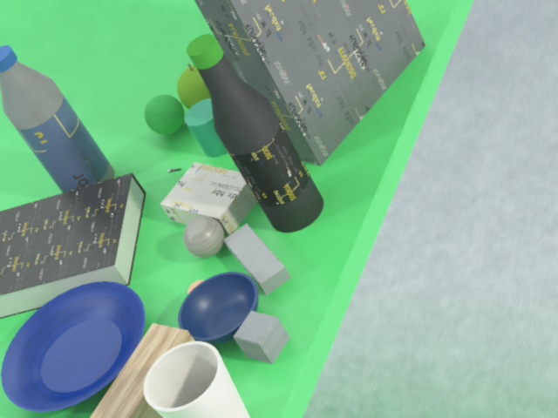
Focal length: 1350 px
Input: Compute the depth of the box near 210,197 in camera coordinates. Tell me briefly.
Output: The z-distance from the camera to the box near 210,197 is 56.1 inches.
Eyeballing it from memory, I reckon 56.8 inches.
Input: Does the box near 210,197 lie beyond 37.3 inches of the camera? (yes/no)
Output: yes
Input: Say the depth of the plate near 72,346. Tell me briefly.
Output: Seen from the camera, the plate near 72,346 lies at a depth of 54.6 inches.
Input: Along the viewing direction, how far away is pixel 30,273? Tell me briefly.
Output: The range from the camera to pixel 30,273 is 57.2 inches.
